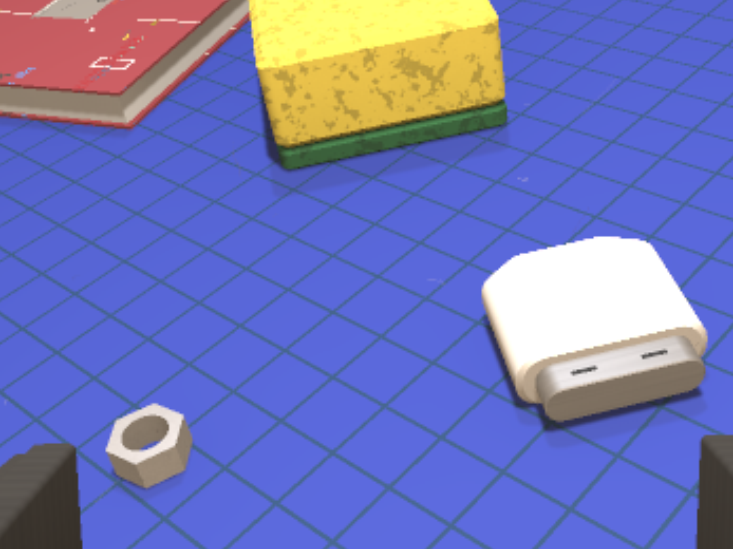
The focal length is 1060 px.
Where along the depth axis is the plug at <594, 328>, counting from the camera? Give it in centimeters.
18.7 cm

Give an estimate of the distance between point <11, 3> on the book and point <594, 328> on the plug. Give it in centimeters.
25.4 cm

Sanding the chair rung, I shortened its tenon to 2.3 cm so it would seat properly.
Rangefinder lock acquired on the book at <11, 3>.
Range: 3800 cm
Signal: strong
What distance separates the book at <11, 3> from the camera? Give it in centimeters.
3800 cm can't be right. It looks like about 35.8 cm.

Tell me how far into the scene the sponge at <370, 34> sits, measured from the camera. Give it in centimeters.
25.1 cm

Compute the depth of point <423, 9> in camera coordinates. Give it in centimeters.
25.7 cm

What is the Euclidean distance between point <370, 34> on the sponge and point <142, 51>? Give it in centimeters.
9 cm

